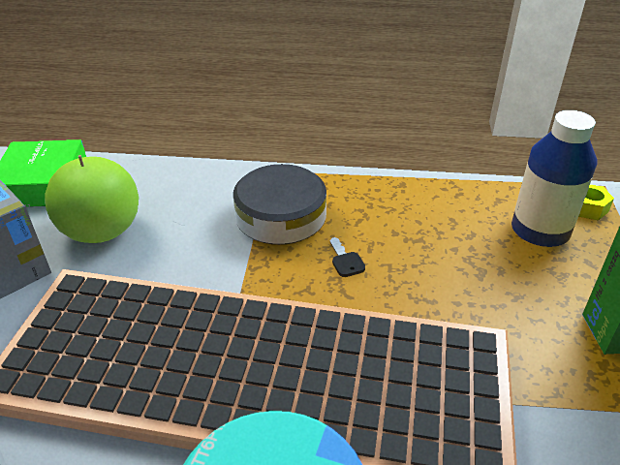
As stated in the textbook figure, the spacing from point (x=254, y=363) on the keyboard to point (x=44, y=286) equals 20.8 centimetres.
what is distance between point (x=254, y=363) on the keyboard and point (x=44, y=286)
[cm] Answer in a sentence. Going straight from point (x=254, y=363) on the keyboard to point (x=44, y=286) covers 20.8 centimetres.
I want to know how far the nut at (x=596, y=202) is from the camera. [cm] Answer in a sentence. Seen from the camera, the nut at (x=596, y=202) lies at a depth of 55.6 centimetres.
